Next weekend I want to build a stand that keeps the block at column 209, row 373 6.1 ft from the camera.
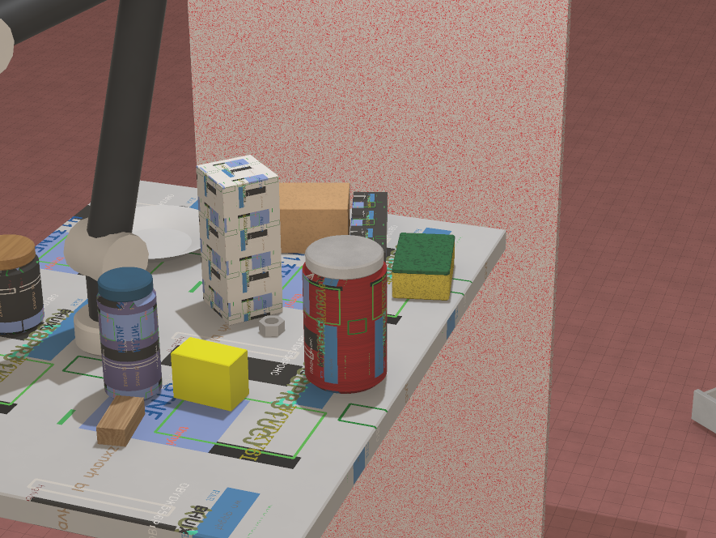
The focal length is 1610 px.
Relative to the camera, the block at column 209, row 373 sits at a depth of 5.5 ft.
